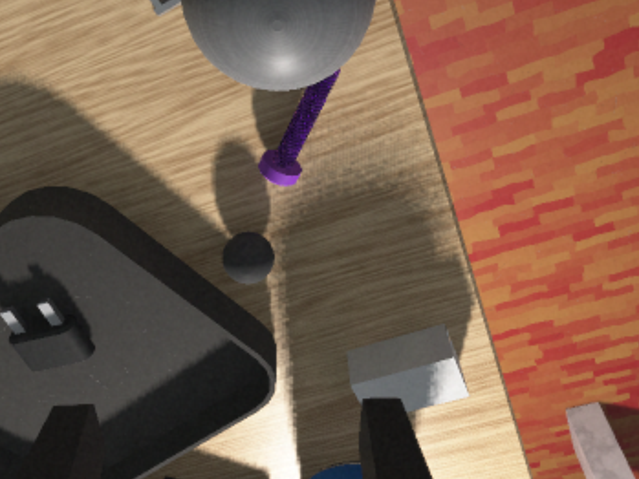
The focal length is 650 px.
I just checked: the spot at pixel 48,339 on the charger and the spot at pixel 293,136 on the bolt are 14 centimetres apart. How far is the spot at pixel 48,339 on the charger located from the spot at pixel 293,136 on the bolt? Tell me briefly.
14 centimetres, as you mentioned.
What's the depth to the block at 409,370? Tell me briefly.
It's 27.9 centimetres away.
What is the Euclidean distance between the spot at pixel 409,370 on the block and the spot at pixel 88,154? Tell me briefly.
I get 15.7 centimetres.
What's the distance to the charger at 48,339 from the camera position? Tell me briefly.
26.7 centimetres.
